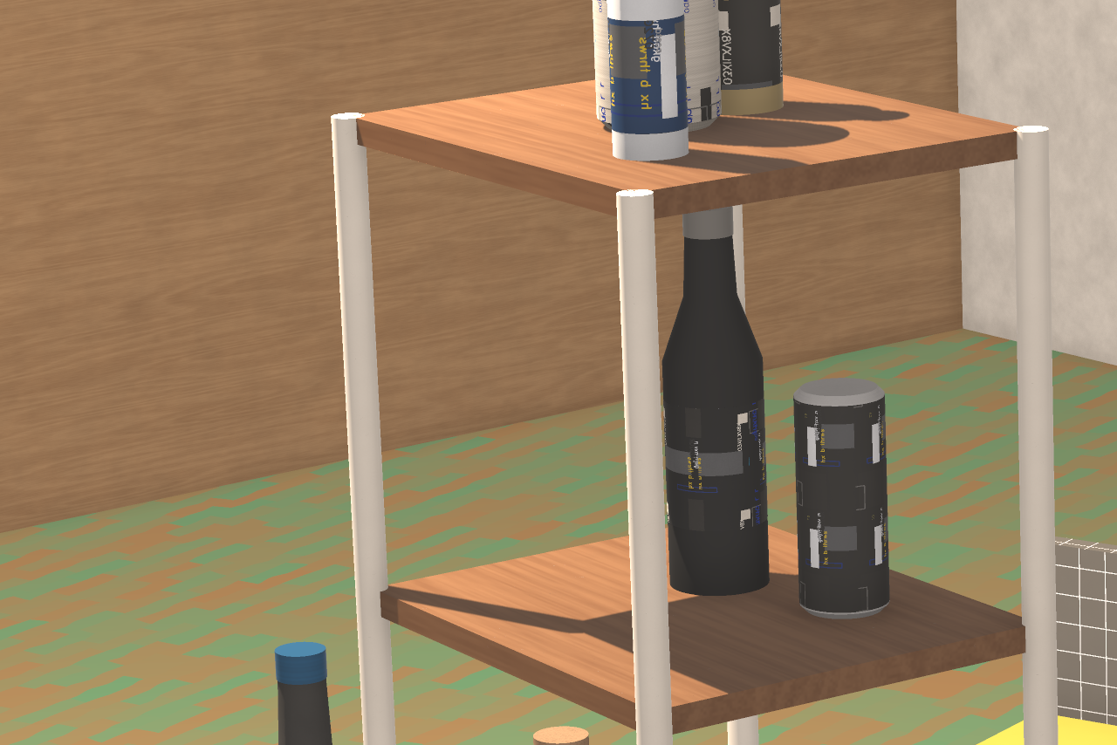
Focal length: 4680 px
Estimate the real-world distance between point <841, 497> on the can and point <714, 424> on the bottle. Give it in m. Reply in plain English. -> The distance is about 0.1 m.
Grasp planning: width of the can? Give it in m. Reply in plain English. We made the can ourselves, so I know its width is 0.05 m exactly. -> I'll go with the given 0.05 m.
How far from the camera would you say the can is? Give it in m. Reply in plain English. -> 2.57 m.
